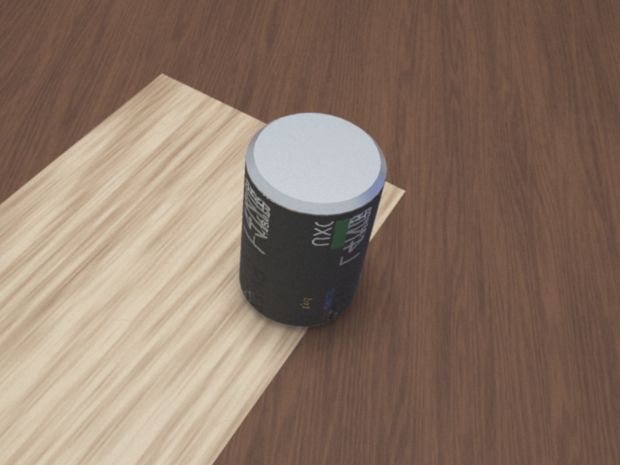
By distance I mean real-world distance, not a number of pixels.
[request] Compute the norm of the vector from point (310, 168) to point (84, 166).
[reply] 0.205 m
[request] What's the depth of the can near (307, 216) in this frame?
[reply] 0.362 m
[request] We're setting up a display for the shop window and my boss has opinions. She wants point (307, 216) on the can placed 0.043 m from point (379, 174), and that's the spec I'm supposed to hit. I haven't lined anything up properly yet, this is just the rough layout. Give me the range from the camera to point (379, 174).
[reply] 0.377 m
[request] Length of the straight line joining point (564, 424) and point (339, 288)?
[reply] 0.151 m
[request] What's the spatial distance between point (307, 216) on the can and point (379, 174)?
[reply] 0.045 m
